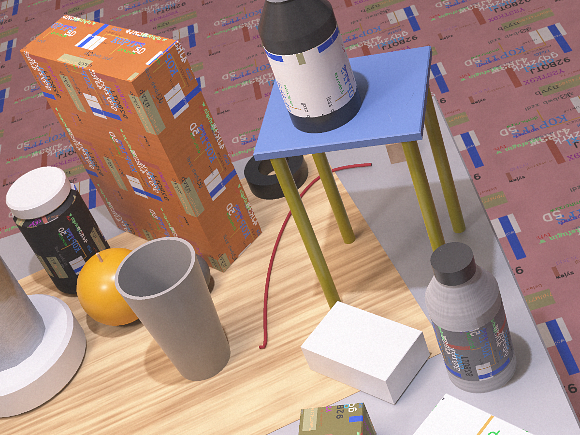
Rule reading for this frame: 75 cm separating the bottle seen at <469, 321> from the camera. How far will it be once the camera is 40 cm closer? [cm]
That comes to 35 cm.
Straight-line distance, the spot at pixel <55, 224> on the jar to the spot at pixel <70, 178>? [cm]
Between the spot at pixel <55, 224> on the jar and the spot at pixel <70, 178>, the distance is 153.5 cm.
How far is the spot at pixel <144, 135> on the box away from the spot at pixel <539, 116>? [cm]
The 3D distance between the spot at pixel <144, 135> on the box and the spot at pixel <539, 116> comes to 138.8 cm.
